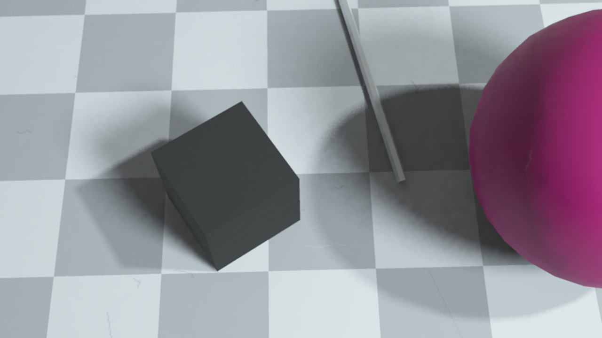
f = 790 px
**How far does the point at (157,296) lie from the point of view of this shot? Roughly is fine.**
23 cm.

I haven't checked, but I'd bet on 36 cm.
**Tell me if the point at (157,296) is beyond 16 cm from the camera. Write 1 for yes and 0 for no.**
1

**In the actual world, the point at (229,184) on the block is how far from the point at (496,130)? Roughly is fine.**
7 cm.

